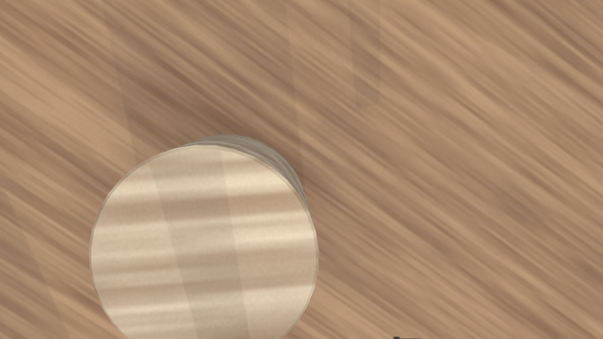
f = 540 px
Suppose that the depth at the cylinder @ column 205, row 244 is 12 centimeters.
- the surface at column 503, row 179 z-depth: 17.8 centimeters
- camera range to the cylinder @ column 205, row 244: 12 centimeters
